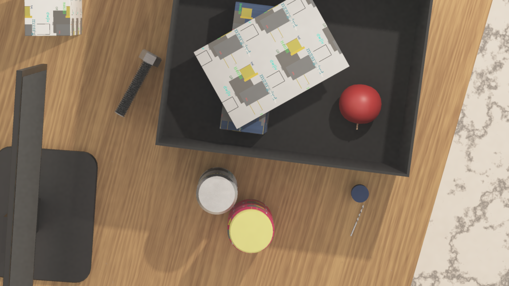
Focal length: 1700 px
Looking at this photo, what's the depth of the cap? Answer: 2.82 meters.
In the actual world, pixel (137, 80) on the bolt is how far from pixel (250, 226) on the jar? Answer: 0.31 meters.
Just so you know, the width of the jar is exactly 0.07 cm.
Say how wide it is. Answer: About 0.07 meters, going by the photo. Is 0.07 cm a typo?
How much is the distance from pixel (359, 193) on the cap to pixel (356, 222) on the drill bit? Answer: 0.05 meters.
